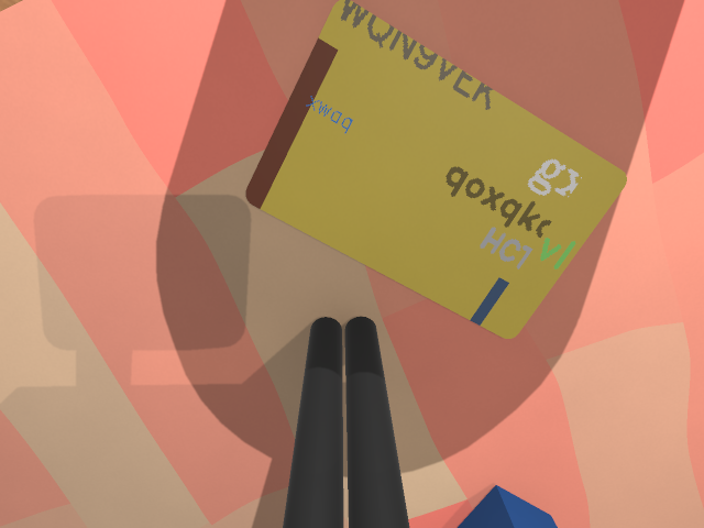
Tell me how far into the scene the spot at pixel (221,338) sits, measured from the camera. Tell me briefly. Looks like 12.2 cm.
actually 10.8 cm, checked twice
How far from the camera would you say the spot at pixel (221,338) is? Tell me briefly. It's 10.8 cm.
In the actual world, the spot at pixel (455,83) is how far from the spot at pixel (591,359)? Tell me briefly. Straight line: 7.8 cm.
